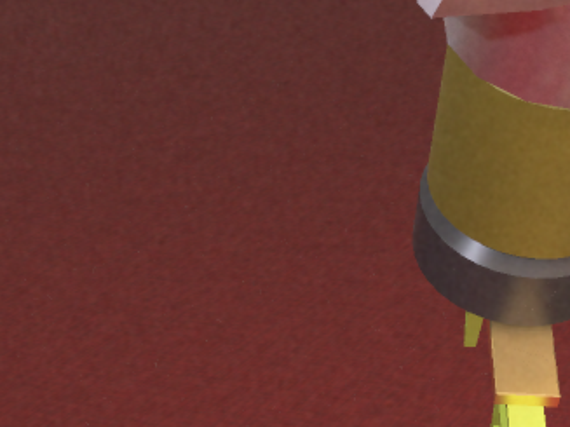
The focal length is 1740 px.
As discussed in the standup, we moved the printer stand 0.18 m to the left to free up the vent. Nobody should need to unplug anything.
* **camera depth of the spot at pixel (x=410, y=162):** 2.2 m
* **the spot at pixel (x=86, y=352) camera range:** 1.65 m
